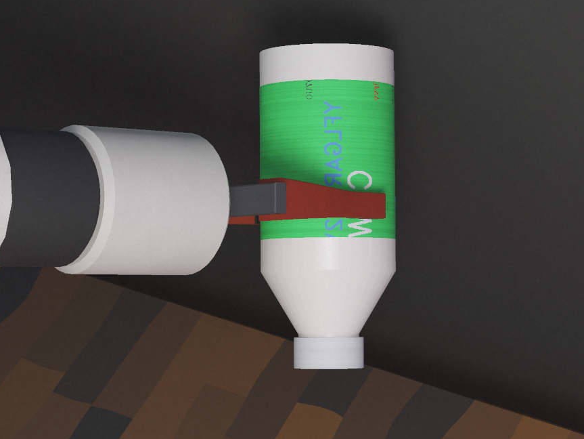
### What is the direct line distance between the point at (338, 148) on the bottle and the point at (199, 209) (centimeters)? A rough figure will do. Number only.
8

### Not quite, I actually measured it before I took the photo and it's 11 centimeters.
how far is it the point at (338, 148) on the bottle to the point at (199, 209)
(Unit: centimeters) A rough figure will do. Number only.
11

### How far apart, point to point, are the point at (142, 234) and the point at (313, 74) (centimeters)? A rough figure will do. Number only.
16

